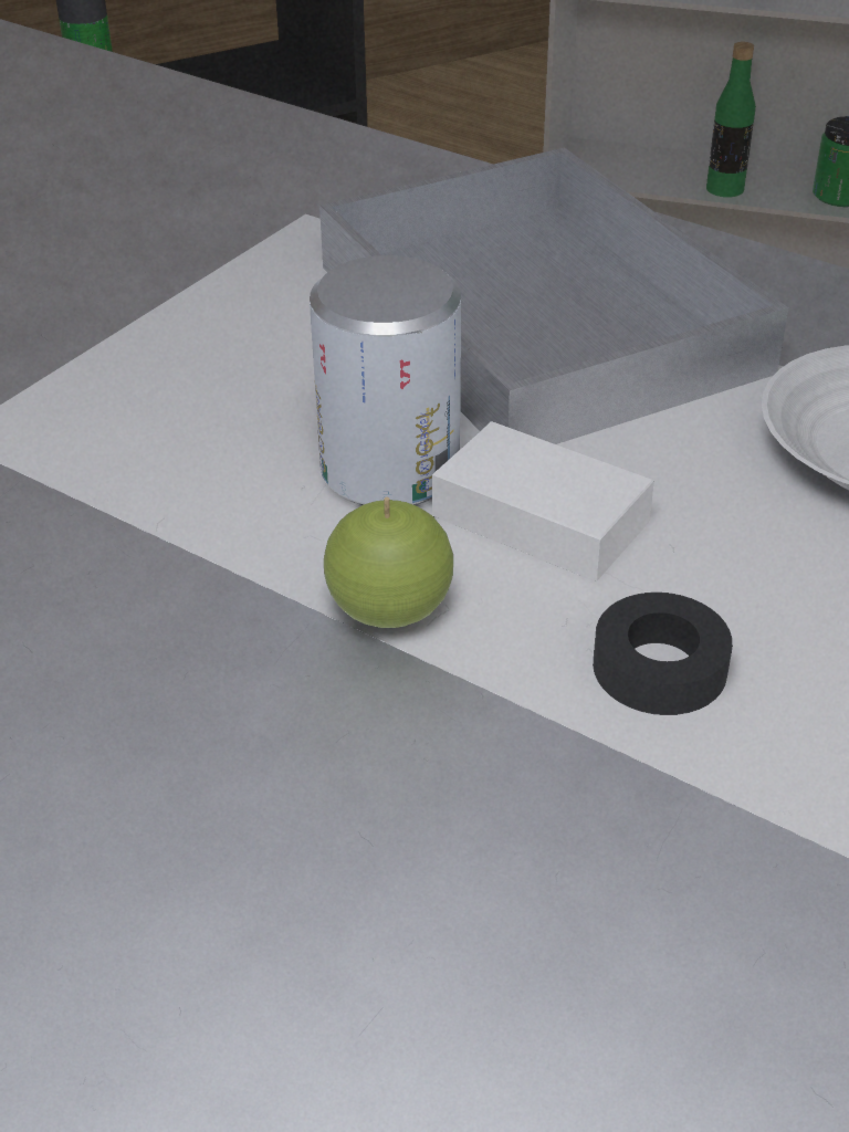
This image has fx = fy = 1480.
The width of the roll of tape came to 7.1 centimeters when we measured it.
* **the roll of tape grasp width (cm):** 7.1
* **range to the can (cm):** 85.1
